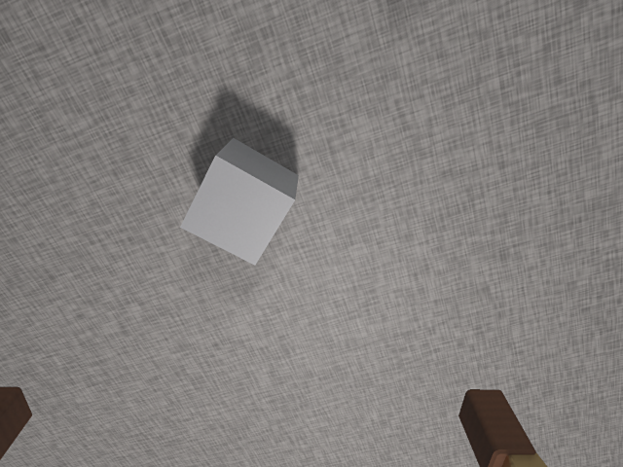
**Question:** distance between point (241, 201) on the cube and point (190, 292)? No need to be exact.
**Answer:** Around 4 inches

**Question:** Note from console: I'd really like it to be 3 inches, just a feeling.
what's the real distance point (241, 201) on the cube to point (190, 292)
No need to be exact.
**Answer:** Around 4 inches

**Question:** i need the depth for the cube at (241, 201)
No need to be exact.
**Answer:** Around 7 inches

